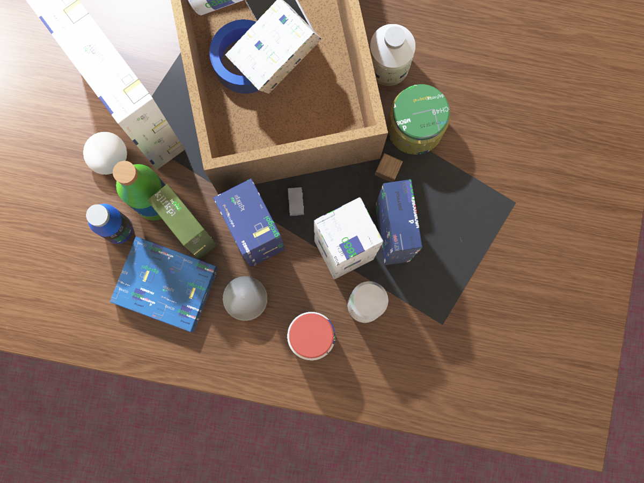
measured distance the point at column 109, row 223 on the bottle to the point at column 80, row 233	14 cm
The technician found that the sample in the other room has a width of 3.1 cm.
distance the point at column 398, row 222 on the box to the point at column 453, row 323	25 cm
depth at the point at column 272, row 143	148 cm
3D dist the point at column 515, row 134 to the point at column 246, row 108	43 cm
